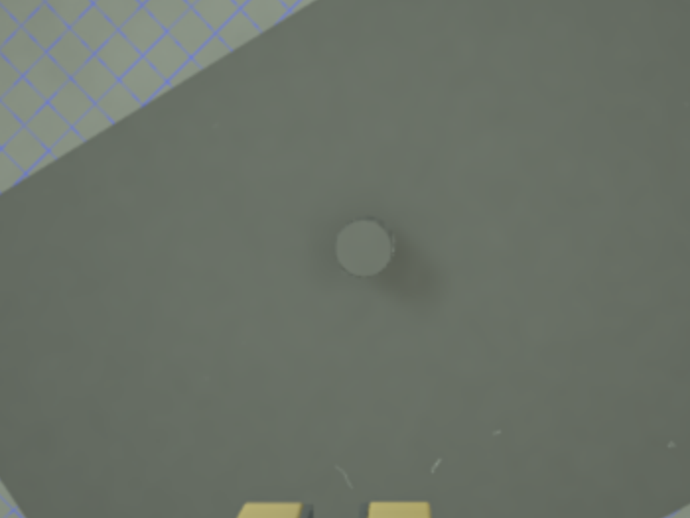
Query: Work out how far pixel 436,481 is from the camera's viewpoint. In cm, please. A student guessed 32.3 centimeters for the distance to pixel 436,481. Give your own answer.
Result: 34.5 cm
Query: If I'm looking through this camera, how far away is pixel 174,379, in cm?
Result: 35.3 cm
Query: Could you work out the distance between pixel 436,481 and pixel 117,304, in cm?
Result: 17.3 cm
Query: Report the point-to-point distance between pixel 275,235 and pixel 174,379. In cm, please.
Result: 8.5 cm
